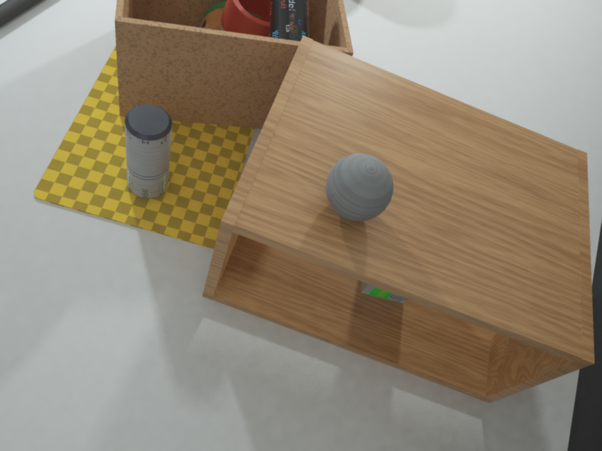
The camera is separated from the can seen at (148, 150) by 0.62 m.
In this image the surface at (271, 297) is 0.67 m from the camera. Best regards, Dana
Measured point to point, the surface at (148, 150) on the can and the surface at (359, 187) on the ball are 0.27 m apart.
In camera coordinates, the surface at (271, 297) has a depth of 0.67 m.
